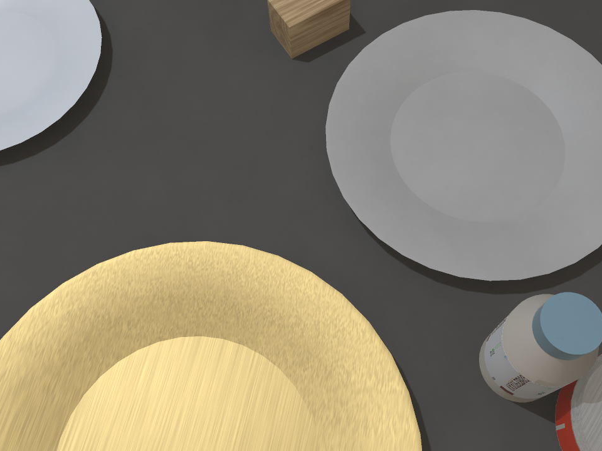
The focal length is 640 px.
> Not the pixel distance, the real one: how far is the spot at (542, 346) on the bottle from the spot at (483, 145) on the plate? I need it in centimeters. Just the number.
17.8
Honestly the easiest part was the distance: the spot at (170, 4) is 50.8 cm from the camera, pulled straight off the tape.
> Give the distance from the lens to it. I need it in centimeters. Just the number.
50.8
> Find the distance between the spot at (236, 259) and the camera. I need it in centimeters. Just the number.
39.9
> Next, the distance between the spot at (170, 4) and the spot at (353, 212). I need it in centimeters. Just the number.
23
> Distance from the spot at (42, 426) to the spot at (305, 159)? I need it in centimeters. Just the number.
23.5
